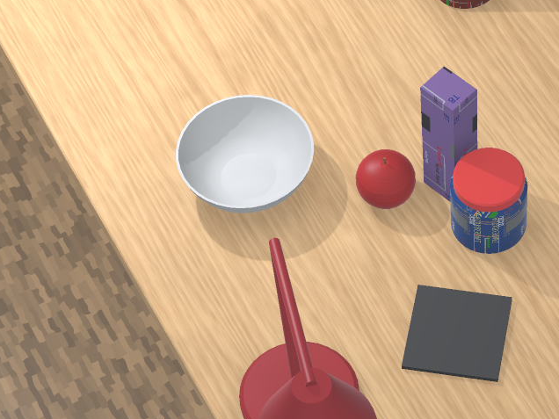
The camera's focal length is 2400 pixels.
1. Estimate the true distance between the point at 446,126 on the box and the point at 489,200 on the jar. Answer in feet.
0.3ft
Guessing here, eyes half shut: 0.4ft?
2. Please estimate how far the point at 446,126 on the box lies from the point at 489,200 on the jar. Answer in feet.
0.3ft
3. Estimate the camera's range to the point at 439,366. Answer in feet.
8.8ft
